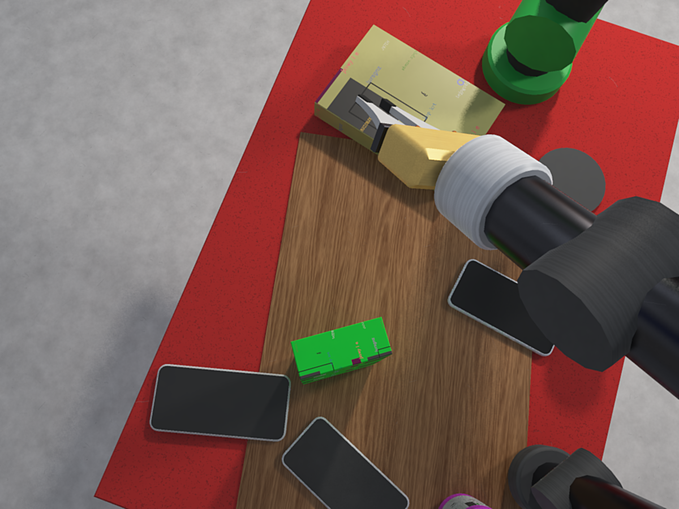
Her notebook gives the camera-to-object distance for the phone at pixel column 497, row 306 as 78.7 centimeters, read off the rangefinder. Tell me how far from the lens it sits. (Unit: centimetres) 78.7
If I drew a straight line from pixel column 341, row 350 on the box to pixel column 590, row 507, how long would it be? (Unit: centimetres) 29.3
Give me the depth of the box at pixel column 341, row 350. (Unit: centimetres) 58.5
